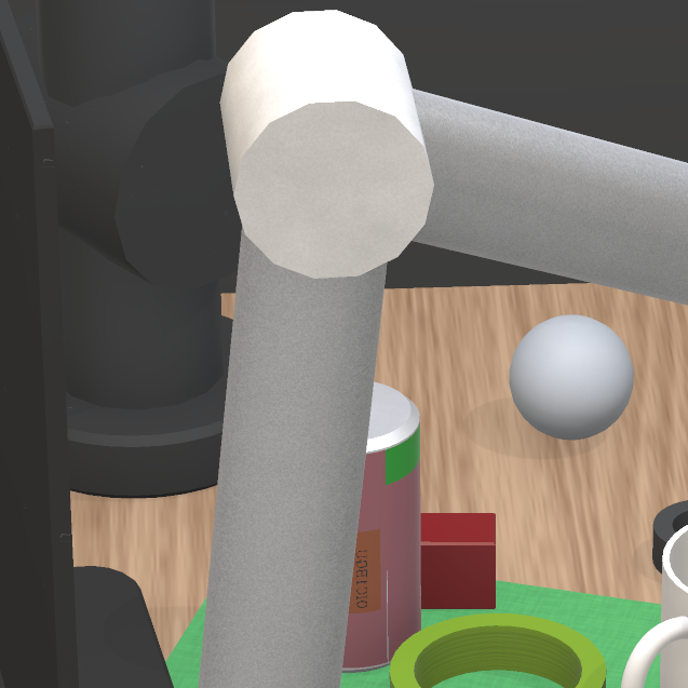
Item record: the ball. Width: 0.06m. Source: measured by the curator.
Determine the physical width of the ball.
0.06m
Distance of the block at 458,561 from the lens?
2.38m
